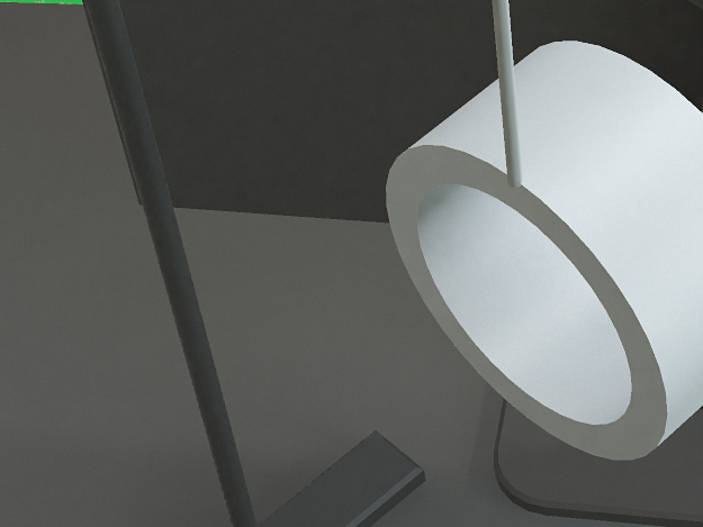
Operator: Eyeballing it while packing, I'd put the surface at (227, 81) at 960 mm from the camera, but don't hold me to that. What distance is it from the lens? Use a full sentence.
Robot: The camera is separated from the surface at (227, 81) by 868 mm.
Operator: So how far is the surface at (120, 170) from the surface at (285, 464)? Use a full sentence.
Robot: Measured point to point, the surface at (120, 170) and the surface at (285, 464) are 196 mm apart.
